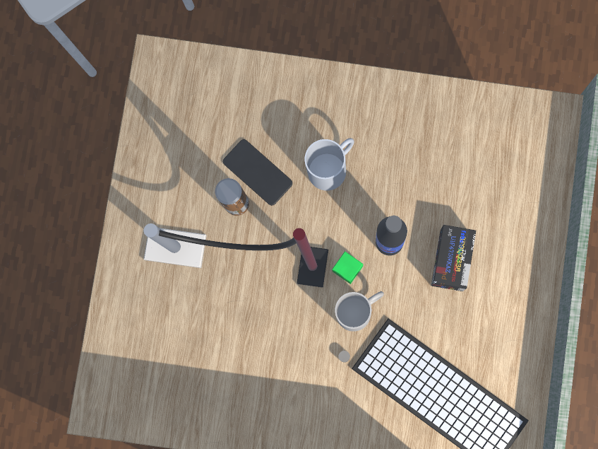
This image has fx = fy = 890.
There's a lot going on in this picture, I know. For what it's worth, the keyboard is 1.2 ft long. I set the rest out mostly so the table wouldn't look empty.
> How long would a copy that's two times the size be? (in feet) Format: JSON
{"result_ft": 2.4}
